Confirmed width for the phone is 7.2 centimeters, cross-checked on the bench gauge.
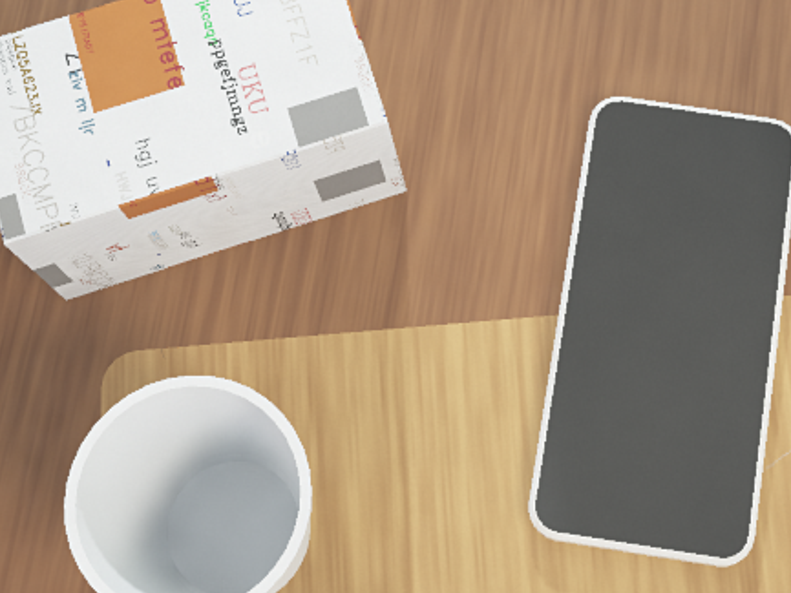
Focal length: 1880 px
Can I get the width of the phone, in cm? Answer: 7.2 centimeters wide.
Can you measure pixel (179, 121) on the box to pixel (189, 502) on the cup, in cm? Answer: It comes to 12.9 centimeters.
